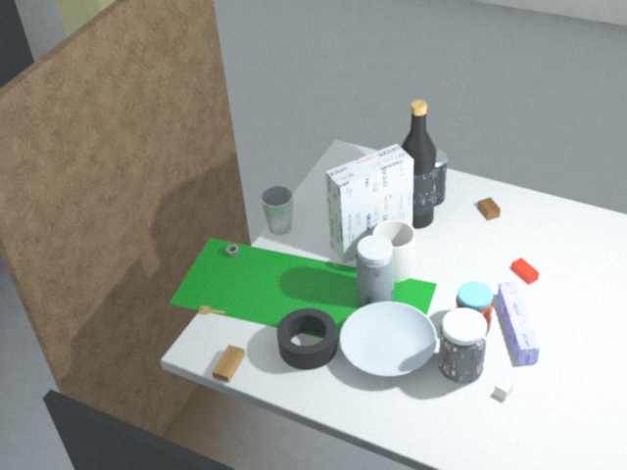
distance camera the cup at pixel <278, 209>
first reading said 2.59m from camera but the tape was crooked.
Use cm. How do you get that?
Real span ≈ 6.1 cm
Endpoints: (264, 210), (292, 210)
Apparent span = 292 − 264 = 28 px
Focal length ≈ 880 px
Depth = focal length × real span / apparent span = 880 × 6.1 / 28 = 191.7 cm
